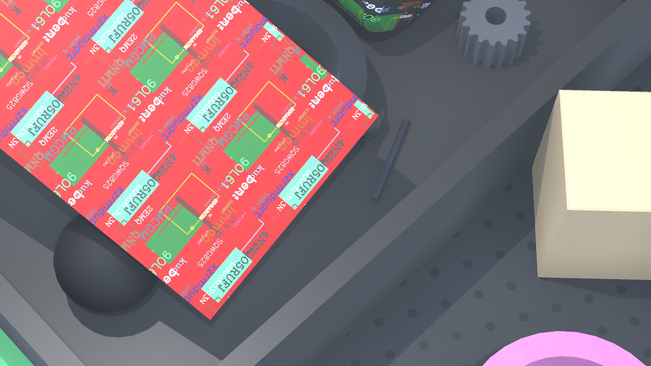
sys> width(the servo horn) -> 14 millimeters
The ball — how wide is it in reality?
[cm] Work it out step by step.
Distance: about 61.1 cm
Edges: (56, 241), (135, 305)
Size in the image = sqrt((135 - 56)^2 + (305 - 241)^2) = 102 px
Focal length: about 1290 px
Actual size = distance * size in the image / focal length = 61.1 * 102 / 1290 = 4.8 cm
